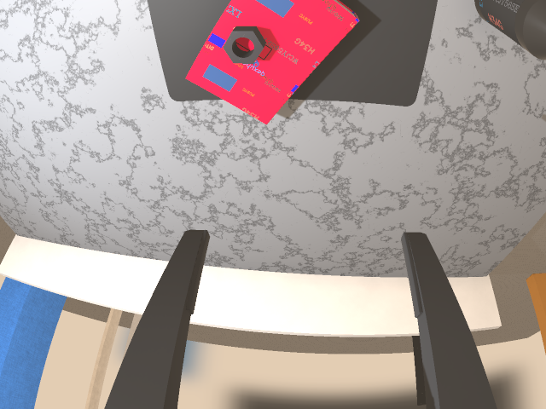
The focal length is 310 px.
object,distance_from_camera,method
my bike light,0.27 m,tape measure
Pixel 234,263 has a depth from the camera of 0.76 m.
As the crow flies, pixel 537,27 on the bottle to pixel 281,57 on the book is 0.27 m.
